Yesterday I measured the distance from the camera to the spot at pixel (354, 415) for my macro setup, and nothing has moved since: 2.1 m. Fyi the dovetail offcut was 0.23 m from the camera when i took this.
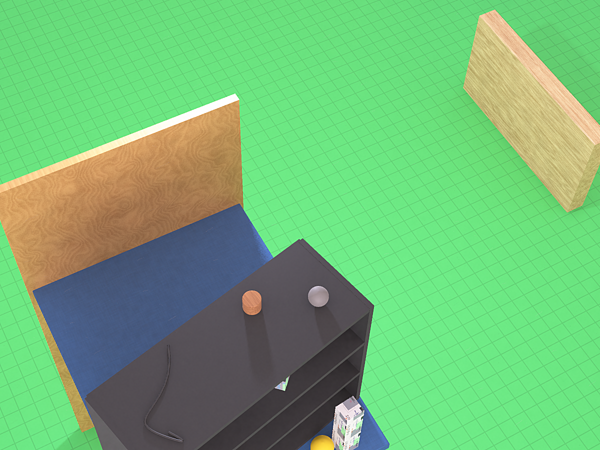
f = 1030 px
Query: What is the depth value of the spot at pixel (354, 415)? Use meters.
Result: 2.1 m
